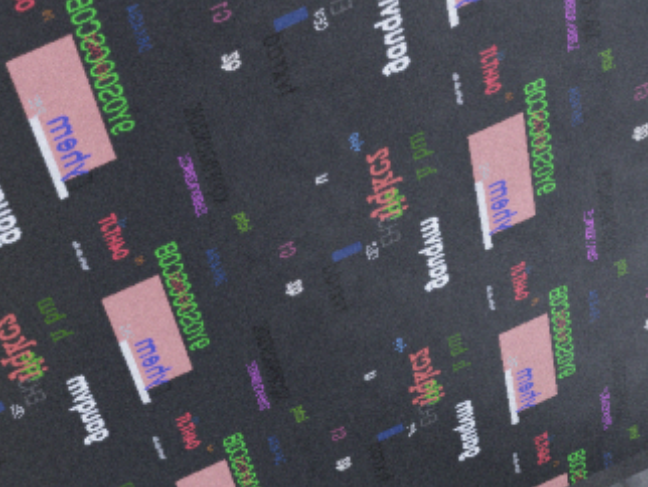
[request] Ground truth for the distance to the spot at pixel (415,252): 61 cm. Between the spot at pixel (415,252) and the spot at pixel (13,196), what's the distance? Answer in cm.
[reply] 12 cm
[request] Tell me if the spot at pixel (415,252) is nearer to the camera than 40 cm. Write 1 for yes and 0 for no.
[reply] 0
